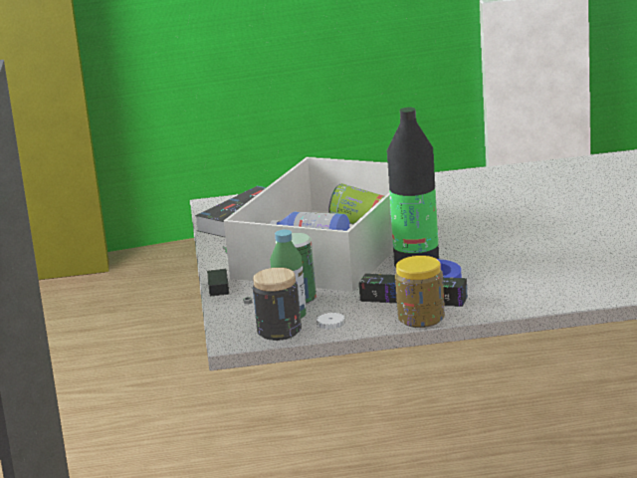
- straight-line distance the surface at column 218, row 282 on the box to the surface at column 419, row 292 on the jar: 1.4 feet
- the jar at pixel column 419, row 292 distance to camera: 8.8 feet
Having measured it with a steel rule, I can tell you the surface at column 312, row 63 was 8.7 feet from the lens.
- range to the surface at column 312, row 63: 8.7 feet
